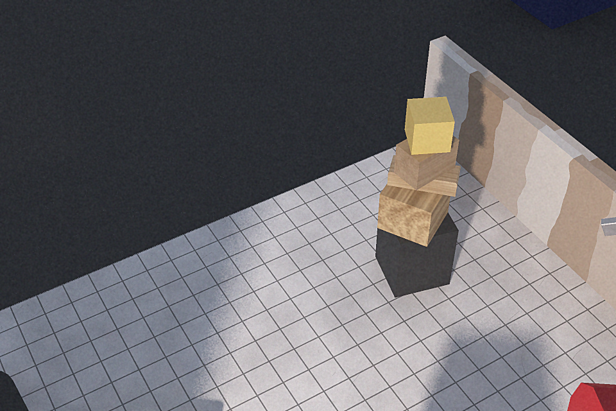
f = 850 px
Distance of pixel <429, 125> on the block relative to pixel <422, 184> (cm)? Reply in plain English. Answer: The vector from pixel <429, 125> on the block to pixel <422, 184> has a length of 6 centimetres.
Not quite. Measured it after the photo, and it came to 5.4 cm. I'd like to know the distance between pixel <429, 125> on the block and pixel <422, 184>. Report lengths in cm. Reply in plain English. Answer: In the real scene, pixel <429, 125> on the block and pixel <422, 184> are separated by 5.4 centimetres, point to point.
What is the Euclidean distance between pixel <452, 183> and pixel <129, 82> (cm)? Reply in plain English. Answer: A straight line from pixel <452, 183> to pixel <129, 82> would be 170.9 centimetres long.
